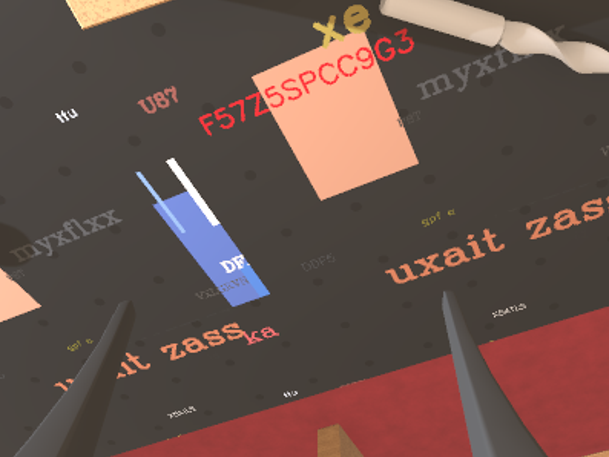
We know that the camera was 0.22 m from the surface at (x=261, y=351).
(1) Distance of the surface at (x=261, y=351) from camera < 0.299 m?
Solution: Yep.
